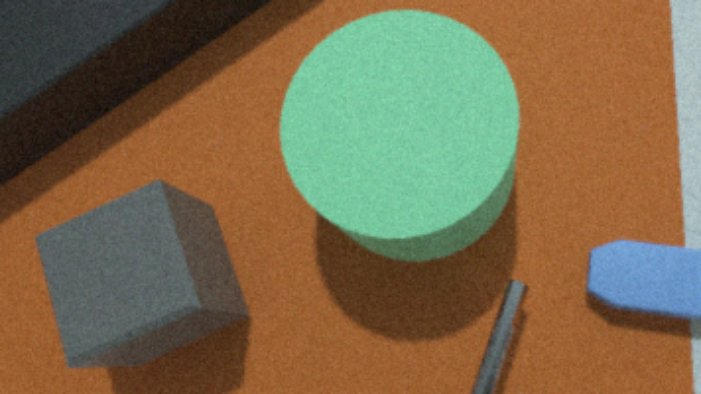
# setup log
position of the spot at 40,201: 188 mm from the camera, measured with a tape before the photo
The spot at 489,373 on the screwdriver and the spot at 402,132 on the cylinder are 55 mm apart.
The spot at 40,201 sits 188 mm from the camera.
